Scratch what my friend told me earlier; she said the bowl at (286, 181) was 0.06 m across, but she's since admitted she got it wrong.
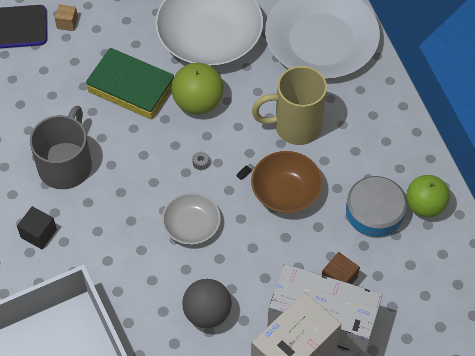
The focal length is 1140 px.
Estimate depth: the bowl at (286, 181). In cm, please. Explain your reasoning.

True size ~ 10.2 cm
Edges: (251, 181), (322, 181)
Size in the image = 322 - 251 = 71 px
Depth = focal length * true size / size in the image = 1140 * 10.2 / 71 = 163.8 cm
